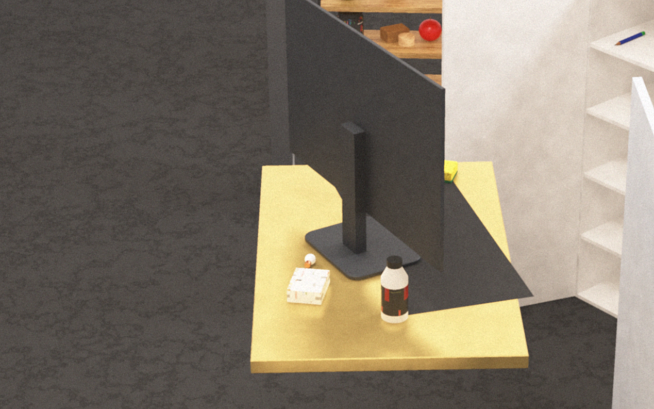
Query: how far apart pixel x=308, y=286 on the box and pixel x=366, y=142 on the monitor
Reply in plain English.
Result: The distance is about 0.31 metres.
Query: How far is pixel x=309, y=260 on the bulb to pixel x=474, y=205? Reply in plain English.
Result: They're about 0.44 metres apart.
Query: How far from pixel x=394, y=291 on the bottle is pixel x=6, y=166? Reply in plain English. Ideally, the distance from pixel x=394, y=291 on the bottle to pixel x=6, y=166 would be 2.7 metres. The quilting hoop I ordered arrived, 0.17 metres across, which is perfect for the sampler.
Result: 2.56 metres or so.
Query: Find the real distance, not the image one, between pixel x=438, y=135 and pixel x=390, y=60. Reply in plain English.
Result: I'd say 0.19 metres.
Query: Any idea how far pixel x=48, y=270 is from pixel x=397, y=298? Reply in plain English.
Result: Around 1.91 metres.
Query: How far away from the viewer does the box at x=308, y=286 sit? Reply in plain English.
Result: I'd estimate 3.58 metres.
